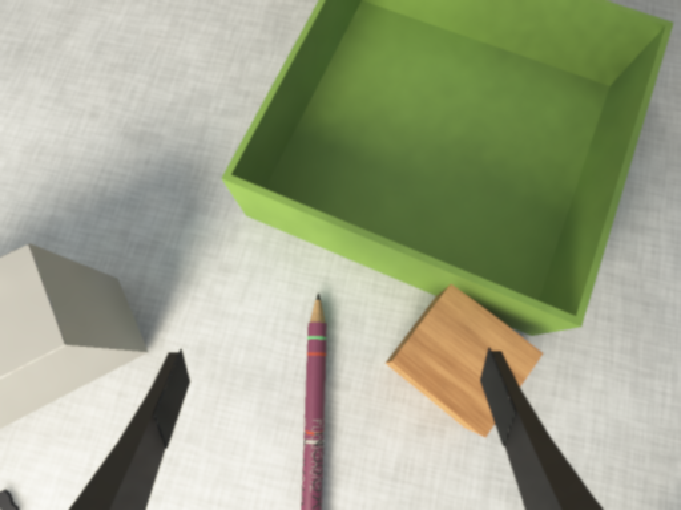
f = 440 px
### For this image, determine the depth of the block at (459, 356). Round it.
19 cm

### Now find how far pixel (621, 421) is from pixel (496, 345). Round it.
9 cm

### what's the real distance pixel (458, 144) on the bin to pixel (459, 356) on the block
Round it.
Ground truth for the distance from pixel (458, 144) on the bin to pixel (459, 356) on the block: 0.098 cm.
That 0.098 cm doesn't fit this picture. I'd estimate 13 cm.

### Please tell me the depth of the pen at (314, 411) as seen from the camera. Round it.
21 cm

